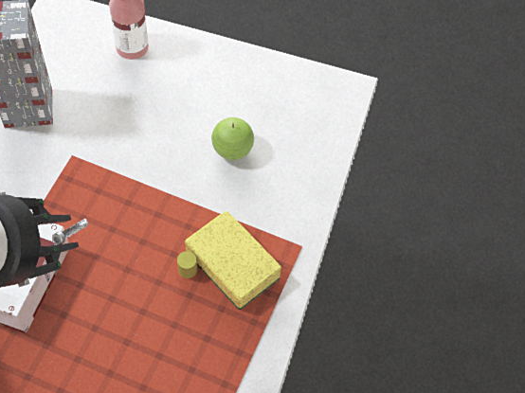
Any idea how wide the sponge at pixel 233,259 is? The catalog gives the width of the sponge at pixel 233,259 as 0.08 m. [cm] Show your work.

Real span ~ 8.0 cm (given)
No estimate is needed, so the answer is 8.0 cm.
